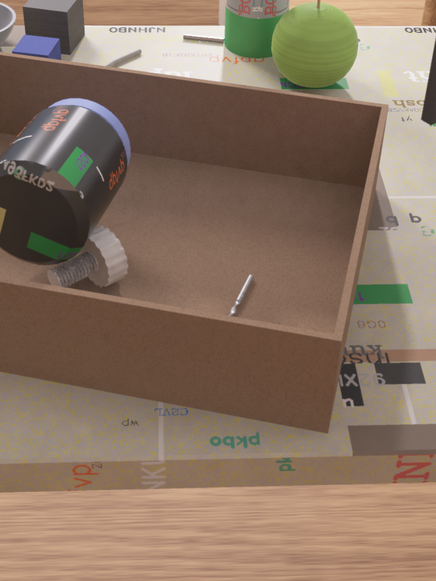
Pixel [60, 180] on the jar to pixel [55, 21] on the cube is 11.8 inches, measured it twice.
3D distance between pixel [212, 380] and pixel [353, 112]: 8.4 inches
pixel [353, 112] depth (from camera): 23.7 inches
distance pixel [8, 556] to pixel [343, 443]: 24.5 inches
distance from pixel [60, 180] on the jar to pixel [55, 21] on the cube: 11.8 inches
